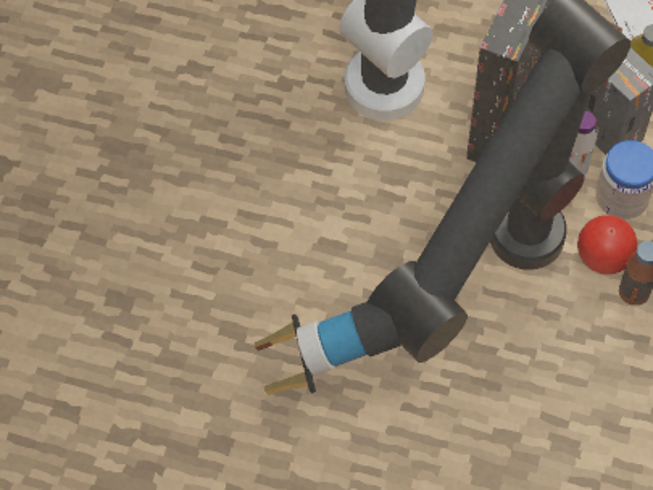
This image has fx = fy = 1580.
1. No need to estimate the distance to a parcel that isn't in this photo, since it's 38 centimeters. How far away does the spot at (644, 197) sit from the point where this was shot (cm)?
About 219 centimeters from the camera.
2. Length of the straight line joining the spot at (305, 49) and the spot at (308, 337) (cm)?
My estimate is 68 centimeters.
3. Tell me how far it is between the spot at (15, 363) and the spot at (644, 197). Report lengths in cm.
About 89 centimeters.
